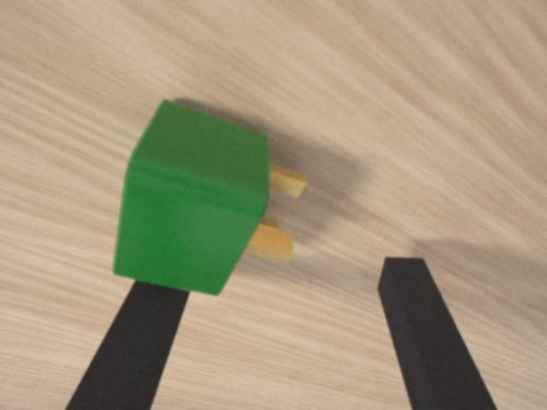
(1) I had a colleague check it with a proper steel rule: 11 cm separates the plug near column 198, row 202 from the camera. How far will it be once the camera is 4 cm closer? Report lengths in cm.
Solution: 7 cm
